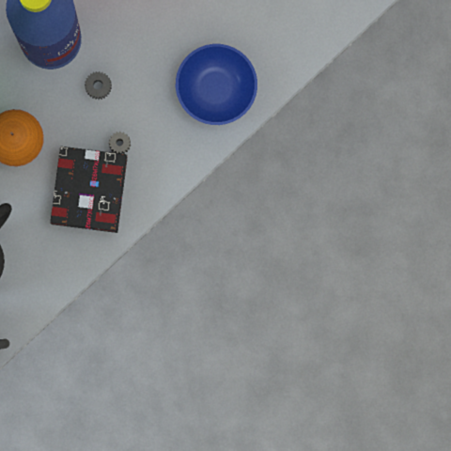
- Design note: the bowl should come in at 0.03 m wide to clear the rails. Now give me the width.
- around 0.08 m
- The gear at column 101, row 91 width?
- around 0.03 m
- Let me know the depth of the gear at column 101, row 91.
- around 1.46 m
